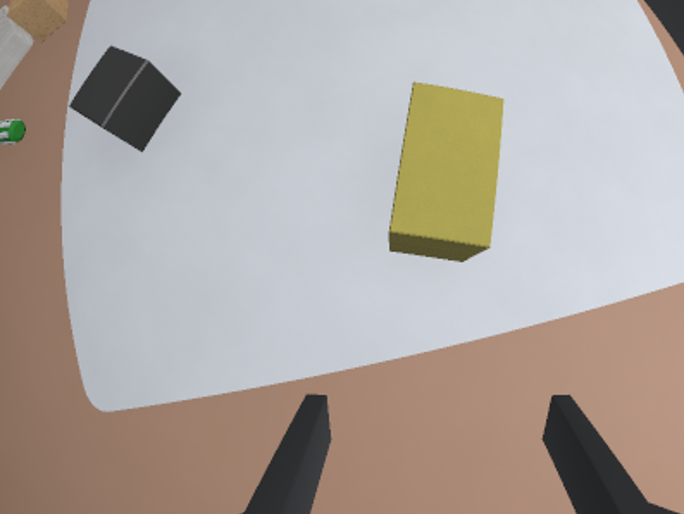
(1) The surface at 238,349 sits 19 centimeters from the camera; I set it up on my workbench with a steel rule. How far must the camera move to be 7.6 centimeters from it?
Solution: 11.4 centimeters.
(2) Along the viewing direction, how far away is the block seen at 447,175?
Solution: About 13.2 centimeters.
